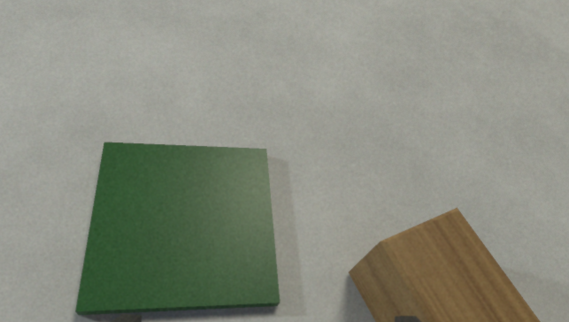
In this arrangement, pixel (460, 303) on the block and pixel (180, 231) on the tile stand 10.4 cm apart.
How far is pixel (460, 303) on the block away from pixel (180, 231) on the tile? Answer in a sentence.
The segment joining pixel (460, 303) on the block and pixel (180, 231) on the tile has a length of 10.4 cm.

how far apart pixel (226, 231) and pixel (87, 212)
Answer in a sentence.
Taking depth into account, pixel (226, 231) and pixel (87, 212) are 5.6 cm apart.

